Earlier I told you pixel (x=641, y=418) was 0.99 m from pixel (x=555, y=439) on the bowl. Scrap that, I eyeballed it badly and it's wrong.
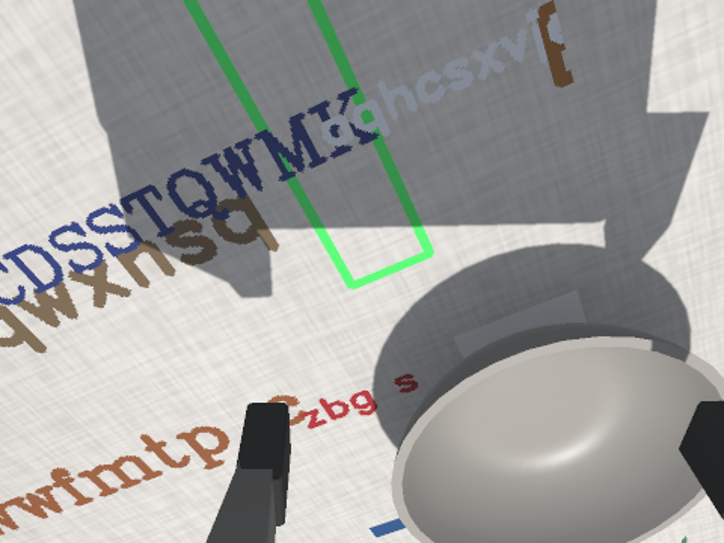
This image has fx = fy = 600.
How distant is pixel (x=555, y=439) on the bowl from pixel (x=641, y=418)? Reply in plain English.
As the crow flies, pixel (x=555, y=439) on the bowl to pixel (x=641, y=418) is 0.027 m.

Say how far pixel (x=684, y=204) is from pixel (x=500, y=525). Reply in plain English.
Pixel (x=684, y=204) and pixel (x=500, y=525) are 0.114 m apart.

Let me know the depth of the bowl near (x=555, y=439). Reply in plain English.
The depth of the bowl near (x=555, y=439) is 0.194 m.

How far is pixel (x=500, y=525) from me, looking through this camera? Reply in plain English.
The camera is separated from pixel (x=500, y=525) by 0.193 m.

